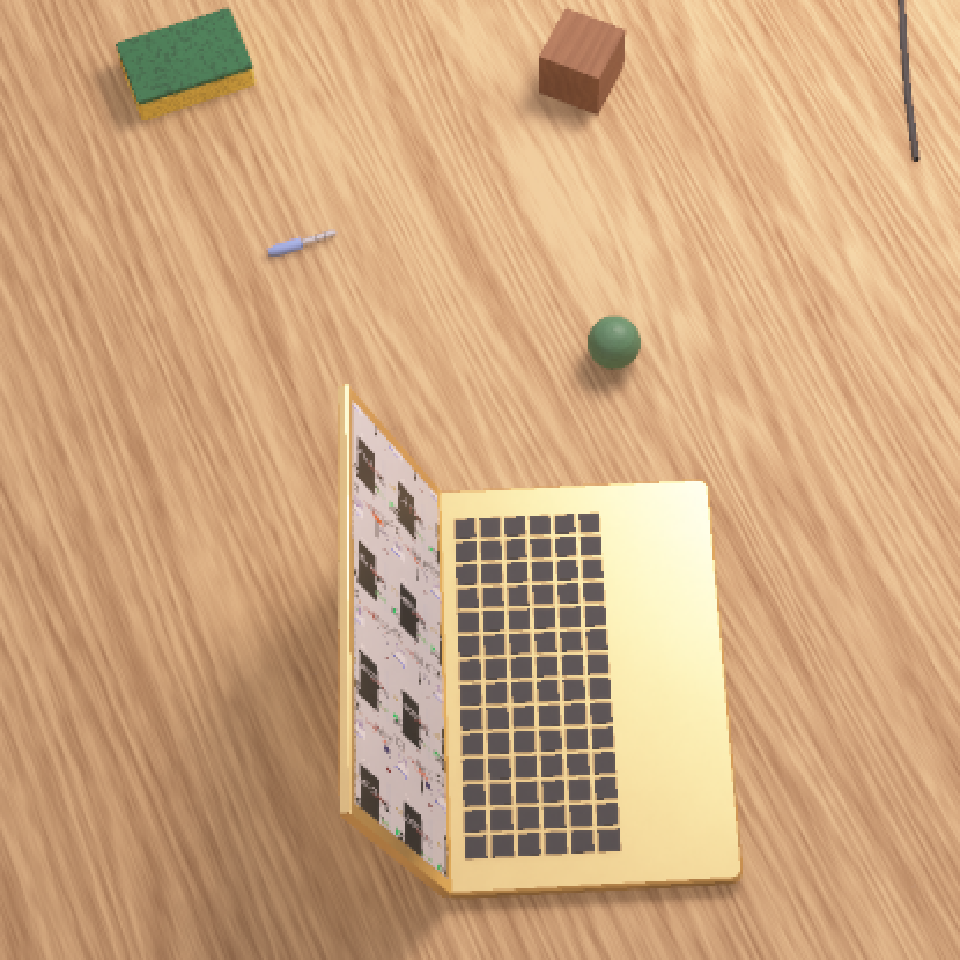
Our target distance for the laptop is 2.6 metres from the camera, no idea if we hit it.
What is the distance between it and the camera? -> 2 metres.
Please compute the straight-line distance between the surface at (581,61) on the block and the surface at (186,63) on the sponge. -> 0.3 metres.
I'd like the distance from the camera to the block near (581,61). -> 2.2 metres.
